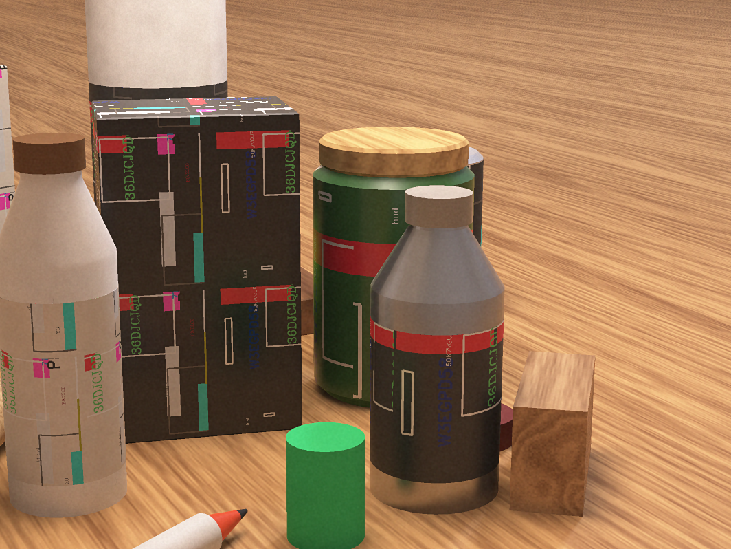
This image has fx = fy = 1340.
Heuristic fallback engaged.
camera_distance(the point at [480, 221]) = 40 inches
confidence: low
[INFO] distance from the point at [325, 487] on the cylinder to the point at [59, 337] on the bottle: 5.1 inches
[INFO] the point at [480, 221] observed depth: 34.4 inches
